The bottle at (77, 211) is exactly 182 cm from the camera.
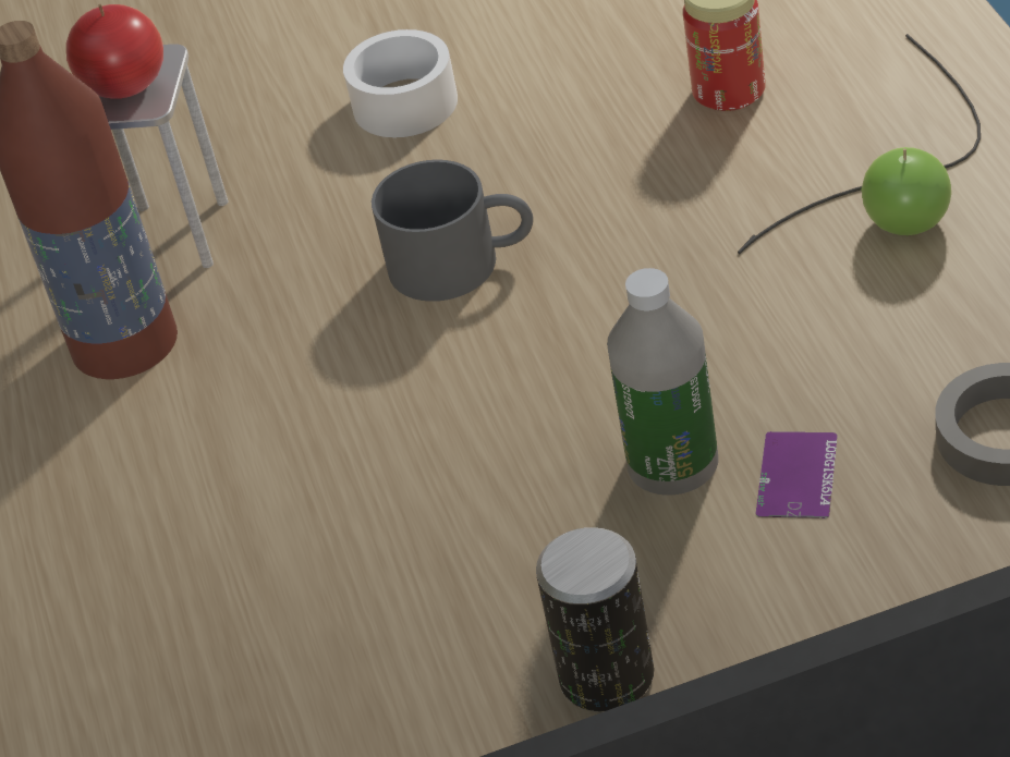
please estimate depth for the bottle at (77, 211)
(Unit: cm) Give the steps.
Depth = 182.0 cm (given)
No estimate is needed, so the answer is 182.0 cm.
